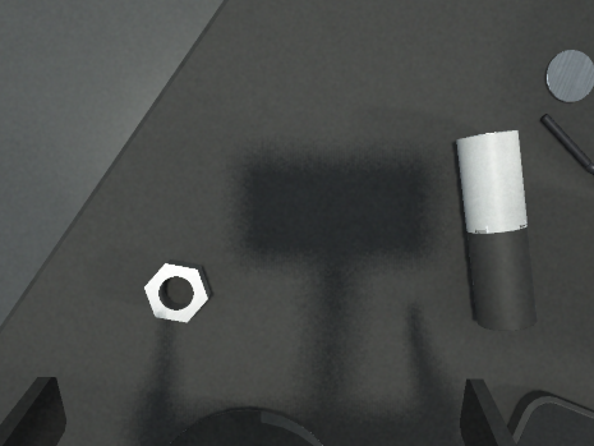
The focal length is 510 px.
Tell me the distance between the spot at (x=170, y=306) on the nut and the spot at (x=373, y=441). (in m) It's about 0.096 m.
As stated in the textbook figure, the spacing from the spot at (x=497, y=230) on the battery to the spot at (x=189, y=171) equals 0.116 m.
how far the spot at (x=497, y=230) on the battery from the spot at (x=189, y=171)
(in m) No need to estimate: it's 0.116 m.
